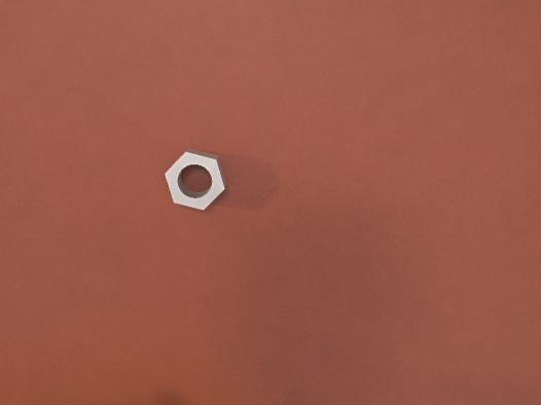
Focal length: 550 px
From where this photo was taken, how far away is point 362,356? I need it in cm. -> 15 cm
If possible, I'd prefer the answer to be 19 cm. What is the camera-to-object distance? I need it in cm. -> 15 cm
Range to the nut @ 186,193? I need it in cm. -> 13.3 cm
